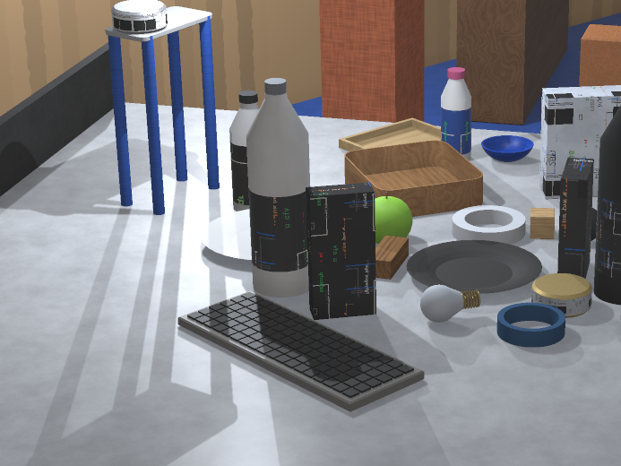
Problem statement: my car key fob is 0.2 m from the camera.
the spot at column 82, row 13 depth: 4.84 m
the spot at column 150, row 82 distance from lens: 2.74 m
